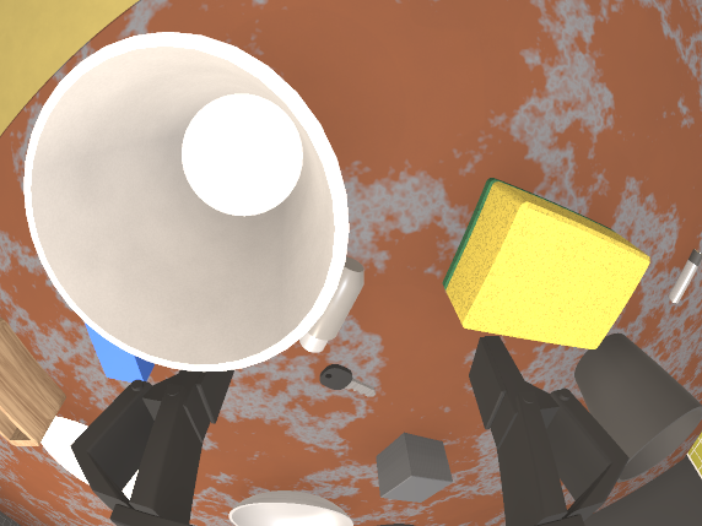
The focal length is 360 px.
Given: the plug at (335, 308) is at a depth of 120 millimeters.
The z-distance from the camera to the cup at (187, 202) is 104 millimeters.
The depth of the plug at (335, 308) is 120 millimeters.
